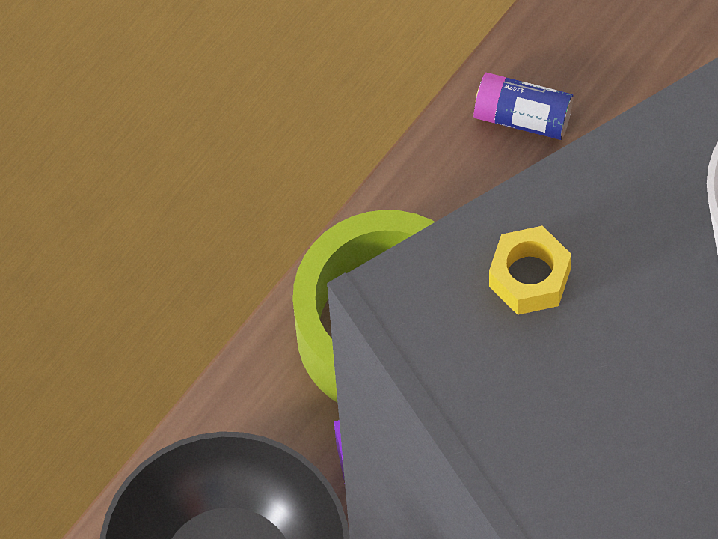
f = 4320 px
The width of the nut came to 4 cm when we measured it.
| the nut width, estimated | 4 cm |
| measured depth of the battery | 281 cm |
